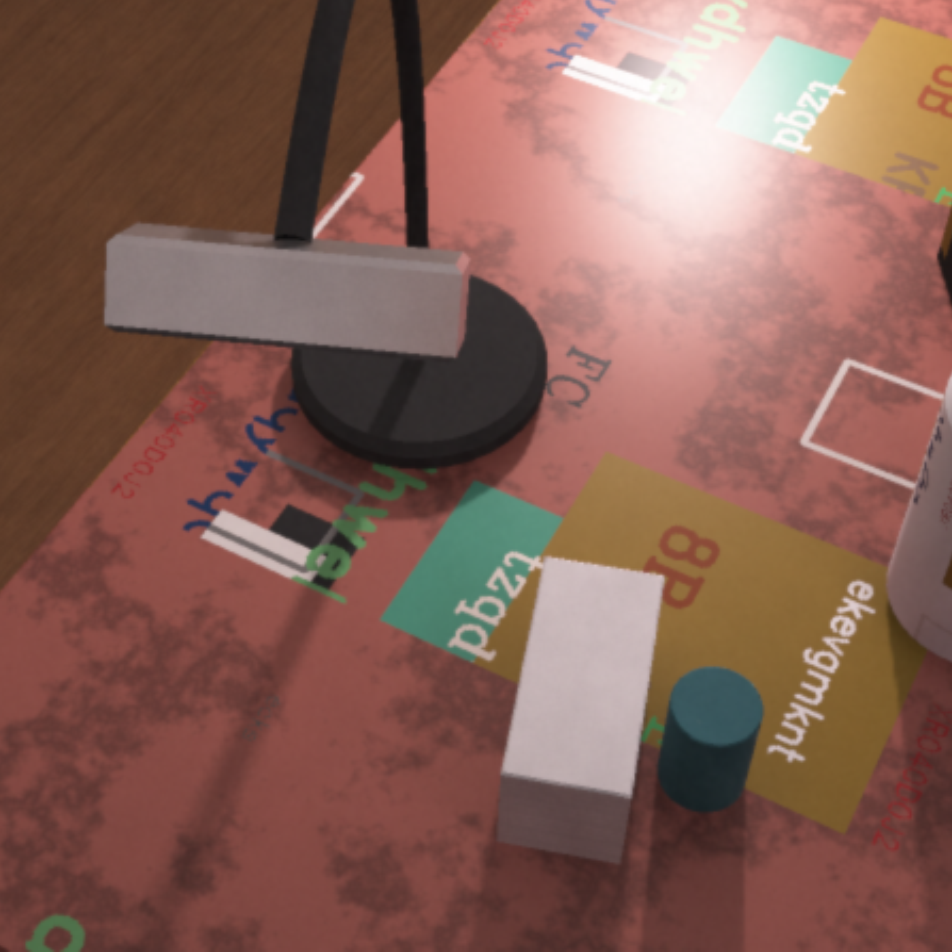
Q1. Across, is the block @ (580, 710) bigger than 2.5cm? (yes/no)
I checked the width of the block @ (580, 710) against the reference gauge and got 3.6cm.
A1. yes

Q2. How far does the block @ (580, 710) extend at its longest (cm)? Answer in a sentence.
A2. It's 8.4cm long.

